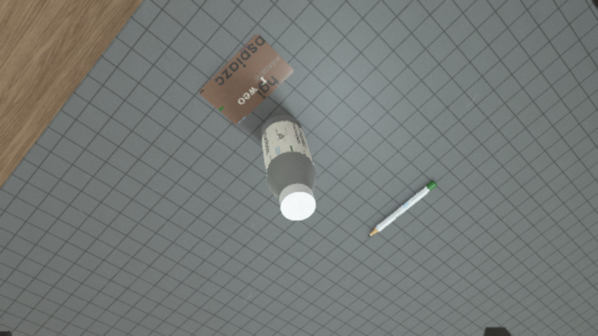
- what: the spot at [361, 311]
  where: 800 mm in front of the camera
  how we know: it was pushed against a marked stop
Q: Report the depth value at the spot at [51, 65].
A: Approx. 1334 mm.
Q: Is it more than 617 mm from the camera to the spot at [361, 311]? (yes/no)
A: Yes.
